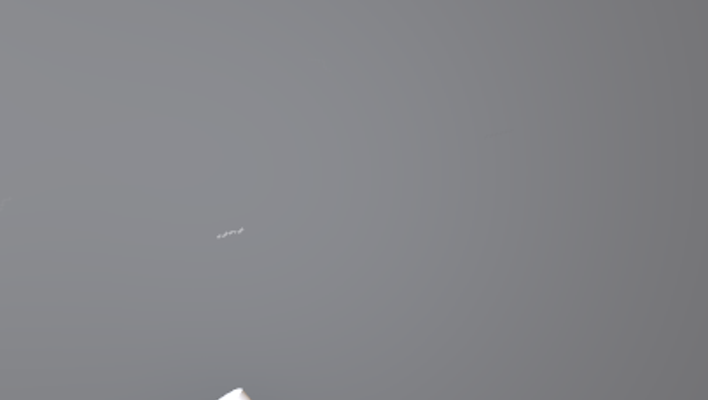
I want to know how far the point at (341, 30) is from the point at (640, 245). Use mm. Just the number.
50
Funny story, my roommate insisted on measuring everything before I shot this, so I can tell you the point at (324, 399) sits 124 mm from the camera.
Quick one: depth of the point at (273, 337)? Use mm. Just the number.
123
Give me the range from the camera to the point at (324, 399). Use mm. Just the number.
124
